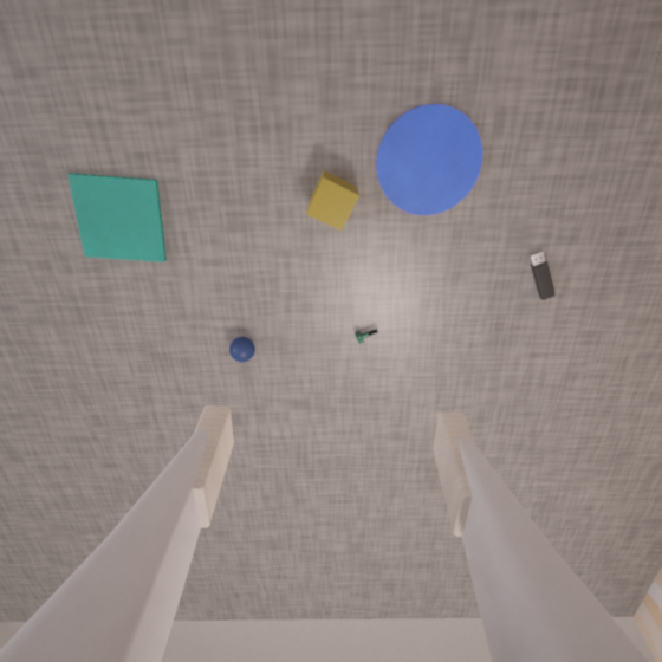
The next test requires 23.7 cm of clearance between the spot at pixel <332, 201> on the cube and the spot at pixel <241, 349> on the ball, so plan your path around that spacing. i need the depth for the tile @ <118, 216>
43.7 cm
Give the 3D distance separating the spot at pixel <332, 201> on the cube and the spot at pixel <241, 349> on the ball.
18.7 cm
